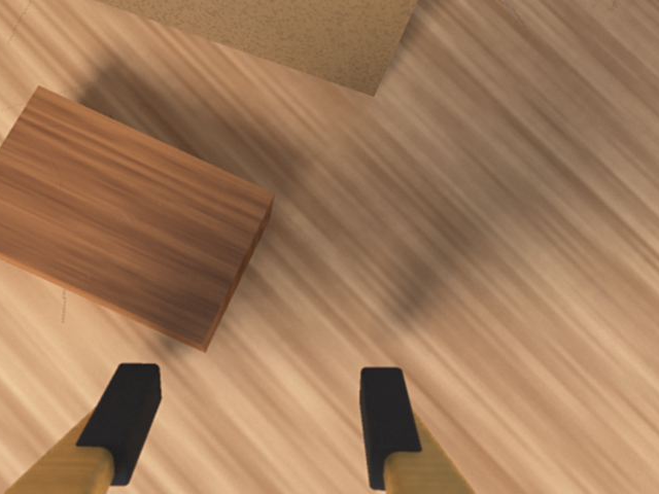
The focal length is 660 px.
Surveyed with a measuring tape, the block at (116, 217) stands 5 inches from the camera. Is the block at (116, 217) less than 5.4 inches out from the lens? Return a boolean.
True
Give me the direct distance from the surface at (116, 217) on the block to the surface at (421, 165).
I get 2.8 inches.
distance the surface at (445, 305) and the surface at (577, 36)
Straight line: 3.2 inches.
